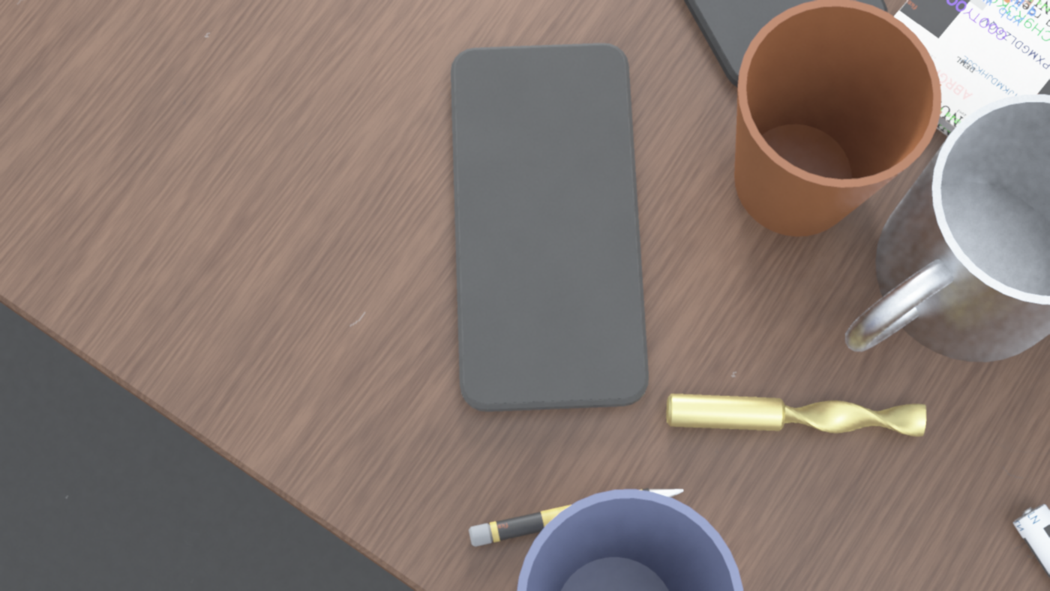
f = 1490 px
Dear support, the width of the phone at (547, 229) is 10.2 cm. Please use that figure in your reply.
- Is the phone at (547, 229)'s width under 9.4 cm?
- Nope.
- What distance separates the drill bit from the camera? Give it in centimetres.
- 79.6 cm.
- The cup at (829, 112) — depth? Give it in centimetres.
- 83.3 cm.
